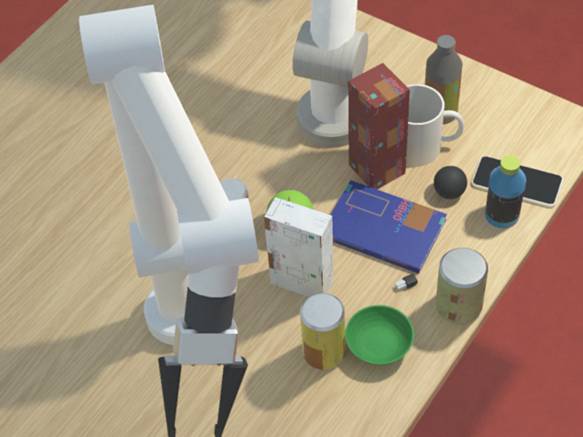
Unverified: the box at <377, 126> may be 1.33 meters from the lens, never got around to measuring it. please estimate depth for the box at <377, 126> It's roughly 1.94 meters from the lens.
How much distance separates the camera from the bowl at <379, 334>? 1.9 meters or so.
